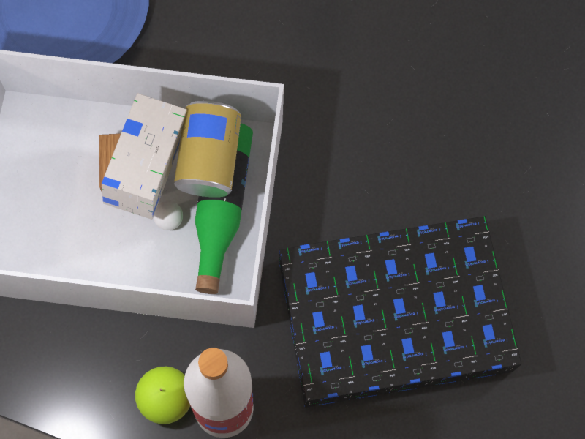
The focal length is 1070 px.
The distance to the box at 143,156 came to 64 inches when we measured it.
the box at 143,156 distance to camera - 64 inches.
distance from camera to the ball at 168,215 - 68 inches.
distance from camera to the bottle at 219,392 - 55 inches.
